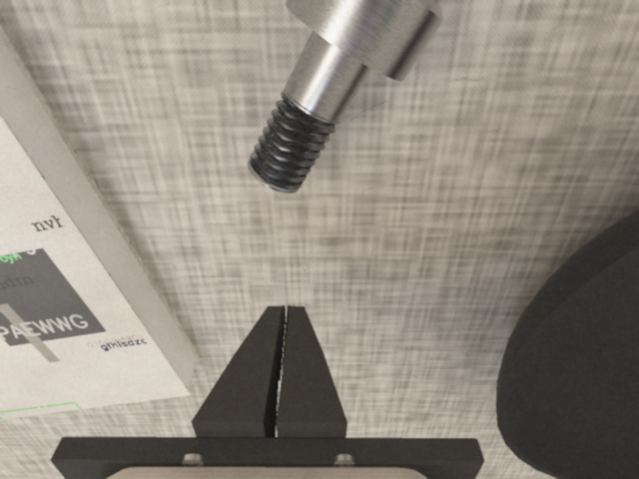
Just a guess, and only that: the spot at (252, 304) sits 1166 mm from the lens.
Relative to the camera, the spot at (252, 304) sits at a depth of 196 mm.
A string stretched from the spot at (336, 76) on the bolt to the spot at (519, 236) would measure 112 mm.
